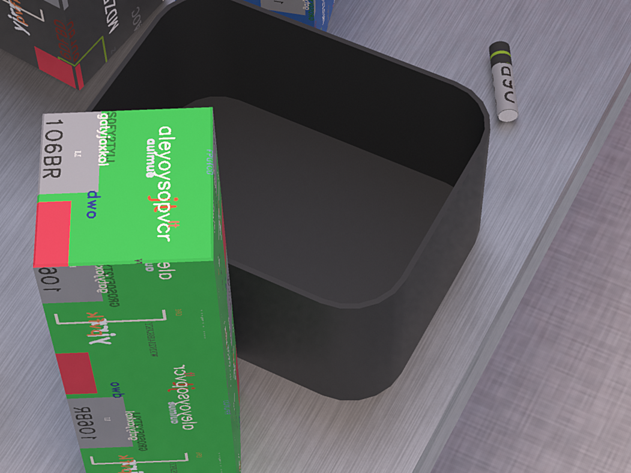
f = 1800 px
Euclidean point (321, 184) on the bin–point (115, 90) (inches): 4.5
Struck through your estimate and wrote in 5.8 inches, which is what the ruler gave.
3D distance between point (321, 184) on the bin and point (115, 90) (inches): 5.8
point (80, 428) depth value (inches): 35.4
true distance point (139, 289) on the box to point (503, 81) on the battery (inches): 16.6
